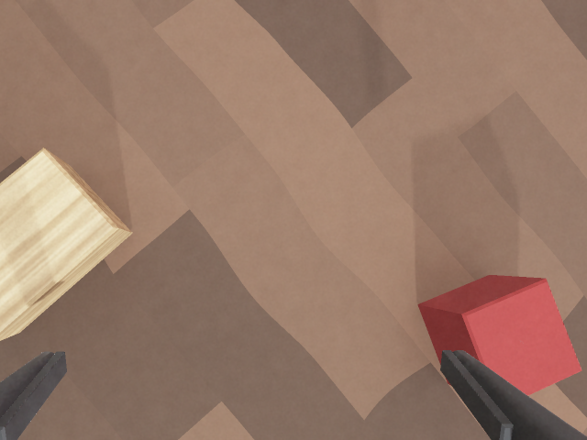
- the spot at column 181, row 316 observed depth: 15 cm.
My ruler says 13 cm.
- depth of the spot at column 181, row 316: 13 cm.
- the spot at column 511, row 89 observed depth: 16 cm.
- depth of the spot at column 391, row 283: 14 cm.
